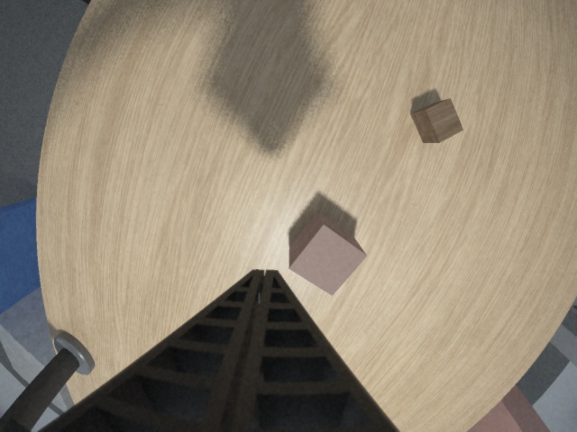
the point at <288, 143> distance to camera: 21.7 cm
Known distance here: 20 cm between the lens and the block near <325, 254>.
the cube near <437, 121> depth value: 18.5 cm
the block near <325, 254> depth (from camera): 20 cm
